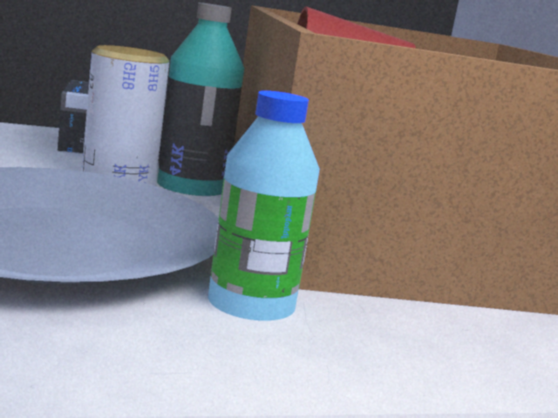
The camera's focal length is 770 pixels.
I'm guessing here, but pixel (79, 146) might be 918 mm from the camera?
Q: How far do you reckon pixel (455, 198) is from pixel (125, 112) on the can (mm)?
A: Roughly 291 mm.
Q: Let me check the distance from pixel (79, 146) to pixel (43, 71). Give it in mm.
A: Roughly 367 mm in a straight line.
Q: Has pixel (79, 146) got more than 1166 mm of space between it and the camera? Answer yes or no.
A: No
